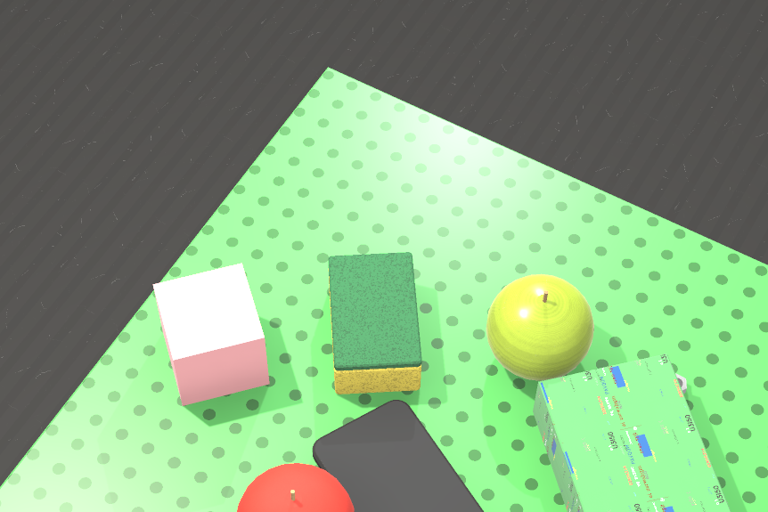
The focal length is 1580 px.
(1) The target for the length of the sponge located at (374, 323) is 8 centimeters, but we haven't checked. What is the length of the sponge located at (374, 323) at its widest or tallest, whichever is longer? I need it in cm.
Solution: 9.4 centimeters.
